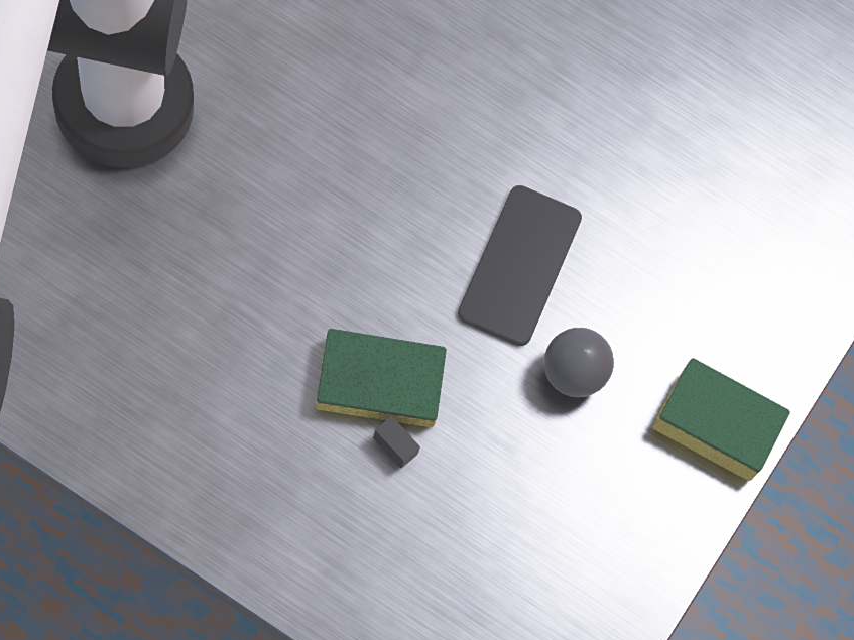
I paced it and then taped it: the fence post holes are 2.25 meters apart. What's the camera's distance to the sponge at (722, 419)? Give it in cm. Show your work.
Real span ≈ 7.9 cm
Endpoints: (703, 455), (742, 383)
Span in the image = √((742 - 703)² + (455 - 383)²) = 82 px
Focal length ≈ 1960 px
Distance from the camera = focal length × real span / span in the image = 1960 × 7.9 / 82 = 188.8 cm
